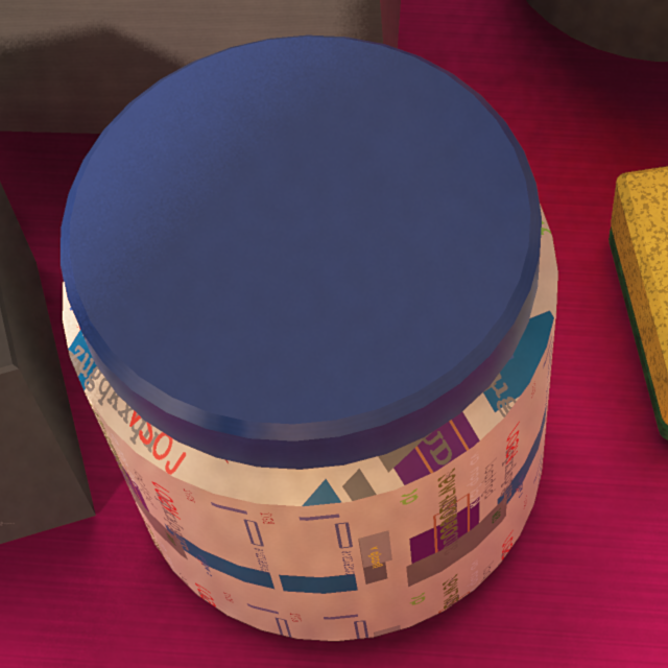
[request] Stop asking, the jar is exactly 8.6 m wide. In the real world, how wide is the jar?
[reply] I think there's been a mix-up: it looks like 8.6 cm, not 8.6 m.
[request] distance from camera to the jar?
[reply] 26.4 cm.
